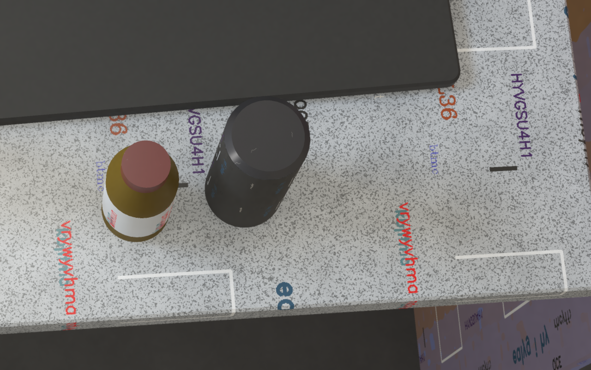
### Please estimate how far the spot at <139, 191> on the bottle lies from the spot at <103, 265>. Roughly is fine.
11 centimeters

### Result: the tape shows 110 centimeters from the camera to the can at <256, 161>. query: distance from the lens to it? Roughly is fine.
110 centimeters

